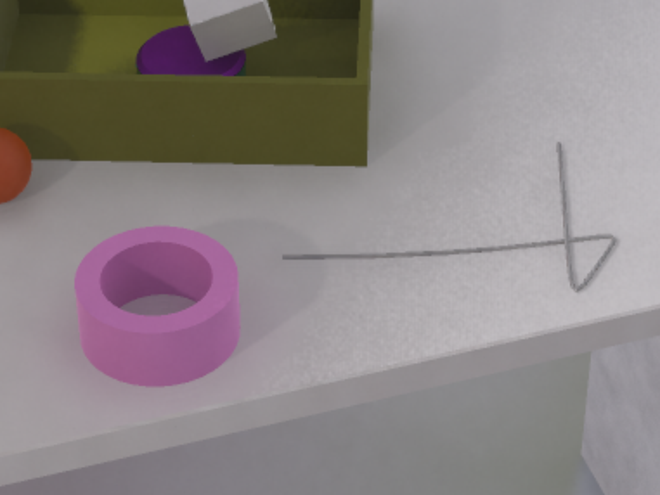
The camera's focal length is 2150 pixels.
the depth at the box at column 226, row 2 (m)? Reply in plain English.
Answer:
Seen from the camera, the box at column 226, row 2 lies at a depth of 1.62m.
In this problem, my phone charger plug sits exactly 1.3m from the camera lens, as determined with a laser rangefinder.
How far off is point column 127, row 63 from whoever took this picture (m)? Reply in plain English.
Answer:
The distance from the camera to point column 127, row 63 is 1.71m.
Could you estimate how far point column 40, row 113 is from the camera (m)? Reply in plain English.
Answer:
Along the camera's viewing axis, point column 40, row 113 is 1.59m out.
